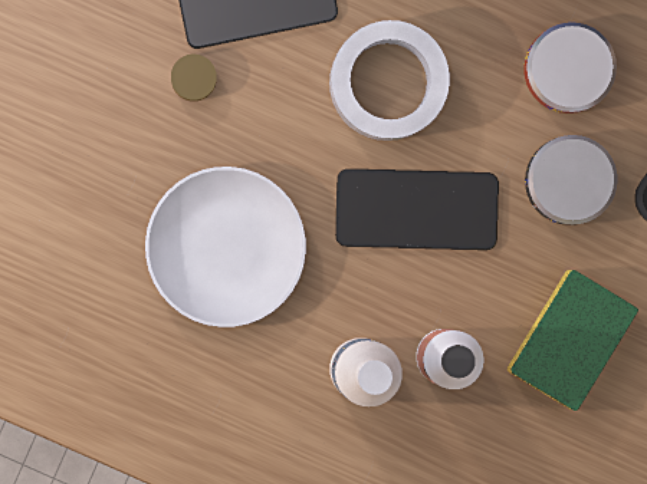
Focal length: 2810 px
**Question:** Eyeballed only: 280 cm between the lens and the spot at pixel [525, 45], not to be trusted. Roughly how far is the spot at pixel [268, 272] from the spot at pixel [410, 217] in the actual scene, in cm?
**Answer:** 15 cm

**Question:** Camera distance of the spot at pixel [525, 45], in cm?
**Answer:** 271 cm

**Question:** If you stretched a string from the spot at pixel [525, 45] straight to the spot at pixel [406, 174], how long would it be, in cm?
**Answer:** 17 cm

